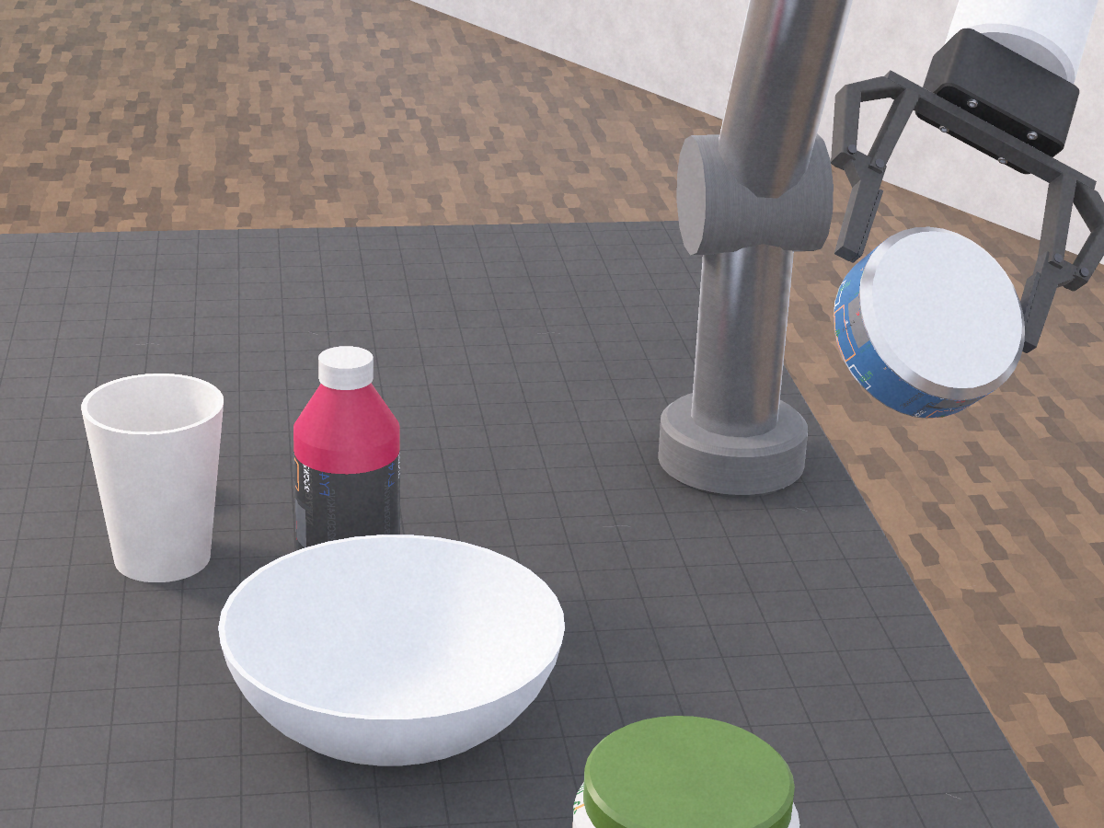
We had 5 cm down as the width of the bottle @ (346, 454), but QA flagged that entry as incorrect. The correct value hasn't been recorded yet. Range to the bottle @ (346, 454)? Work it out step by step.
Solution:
True size ≈ 5.9 cm
Opposite edges: (293, 448), (399, 448)
Size in the image = 399 − 293 = 106 px
Focal length ≈ 1960 px
Distance = focal length × true size ÷ size in the image = 1960 × 5.9 ÷ 106 = 109.1 cm
